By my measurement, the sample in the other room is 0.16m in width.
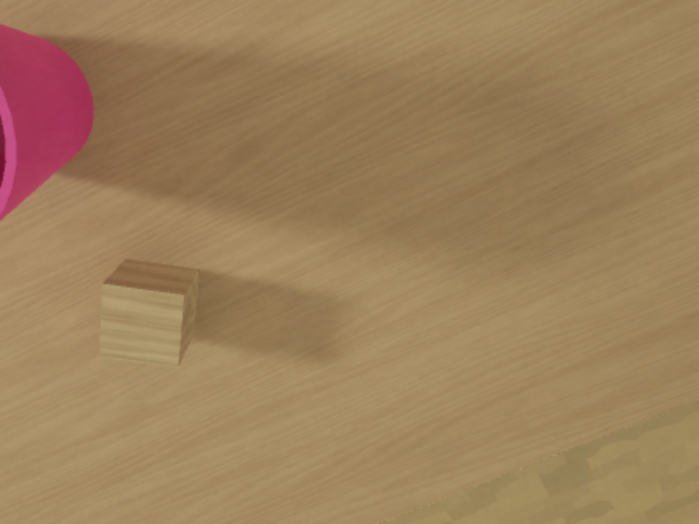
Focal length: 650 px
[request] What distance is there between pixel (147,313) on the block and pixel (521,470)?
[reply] around 0.945m
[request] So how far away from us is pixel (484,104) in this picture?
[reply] around 0.289m
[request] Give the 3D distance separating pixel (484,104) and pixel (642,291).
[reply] around 0.121m
